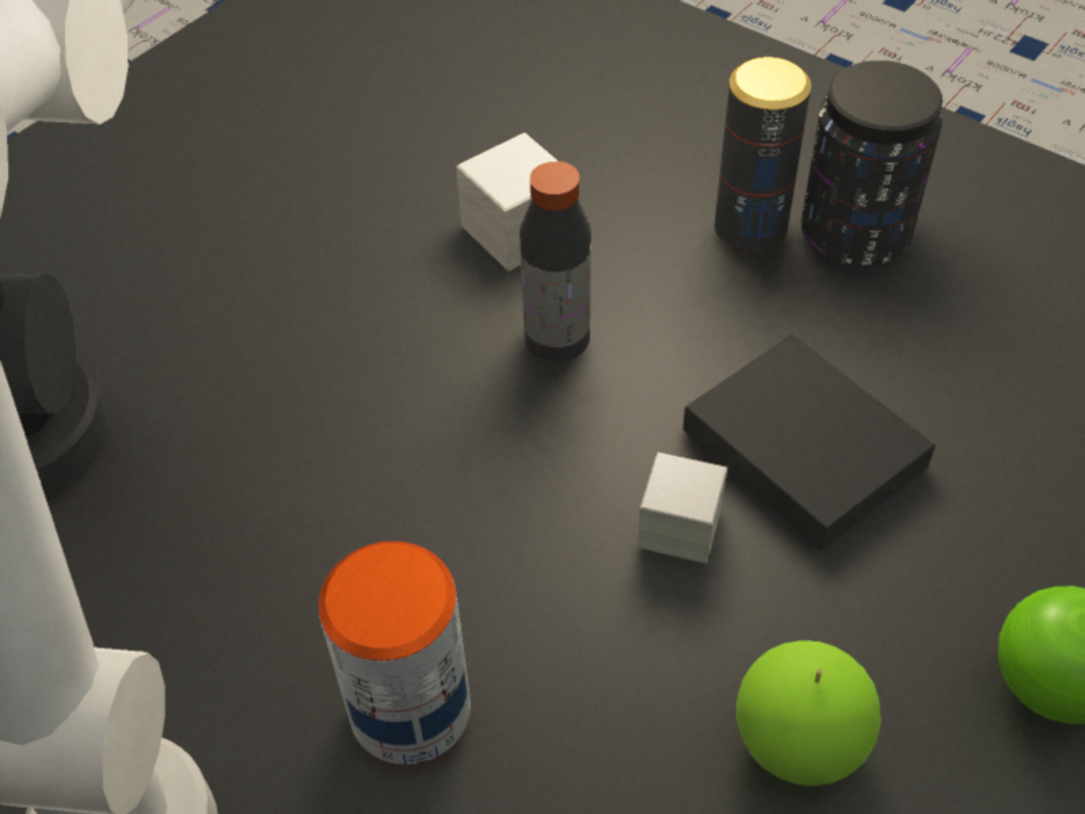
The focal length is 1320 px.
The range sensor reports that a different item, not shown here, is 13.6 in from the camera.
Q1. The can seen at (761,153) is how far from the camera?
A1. around 34.5 in

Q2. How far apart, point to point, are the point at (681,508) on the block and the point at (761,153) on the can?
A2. around 10.4 in

